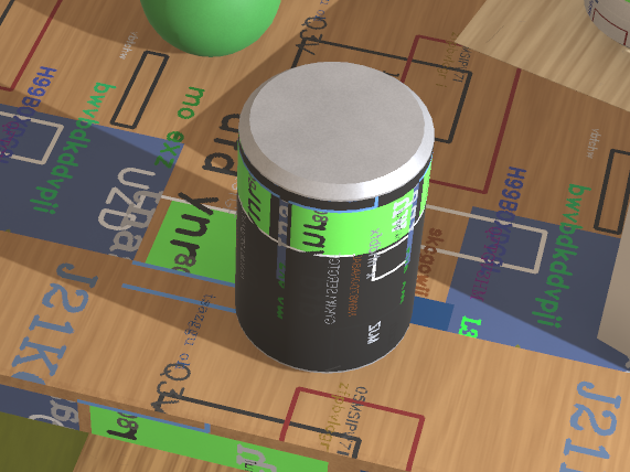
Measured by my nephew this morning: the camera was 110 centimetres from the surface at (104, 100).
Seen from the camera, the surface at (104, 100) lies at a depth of 110 centimetres.
